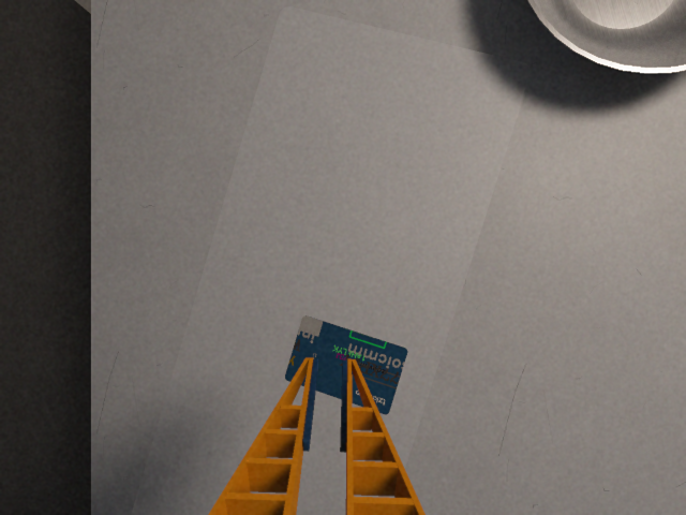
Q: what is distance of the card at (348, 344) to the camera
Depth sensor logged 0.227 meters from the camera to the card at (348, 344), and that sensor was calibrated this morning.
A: 0.227 meters
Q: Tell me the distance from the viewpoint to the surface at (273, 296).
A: 0.233 meters
